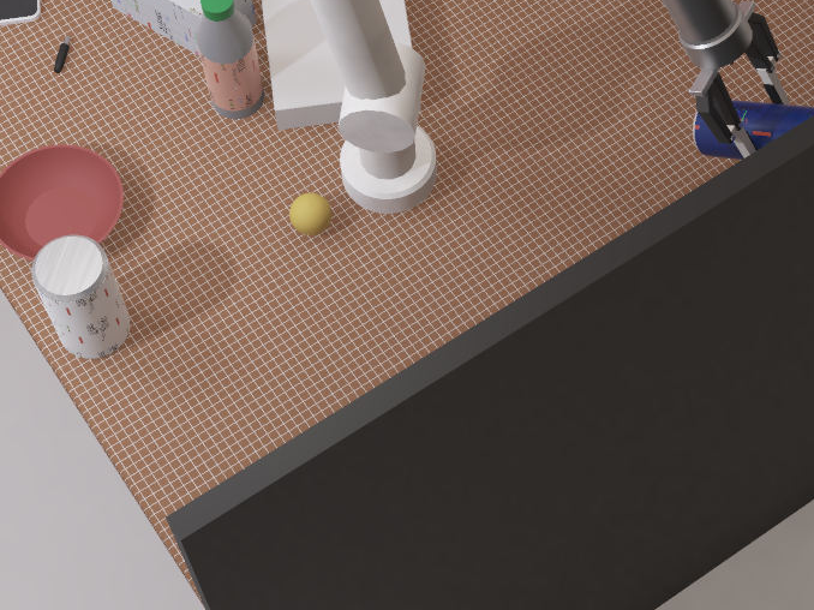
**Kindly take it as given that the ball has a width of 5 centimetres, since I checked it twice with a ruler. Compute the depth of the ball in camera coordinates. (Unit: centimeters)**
226

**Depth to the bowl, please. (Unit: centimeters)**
233

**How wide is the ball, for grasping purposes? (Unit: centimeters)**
5

